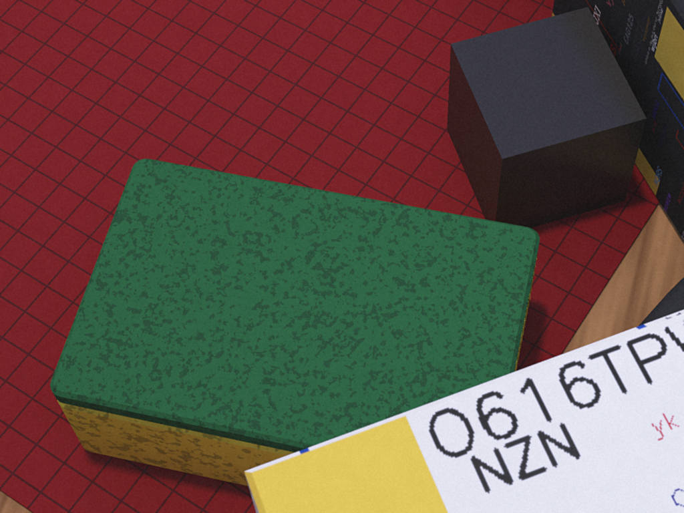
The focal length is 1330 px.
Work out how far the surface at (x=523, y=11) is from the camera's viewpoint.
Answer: Roughly 0.418 m.
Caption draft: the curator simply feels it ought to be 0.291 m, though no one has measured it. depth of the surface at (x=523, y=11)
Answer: Estimated at 0.418 m.
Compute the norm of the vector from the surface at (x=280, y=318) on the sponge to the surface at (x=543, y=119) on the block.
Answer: Looks like 0.088 m.
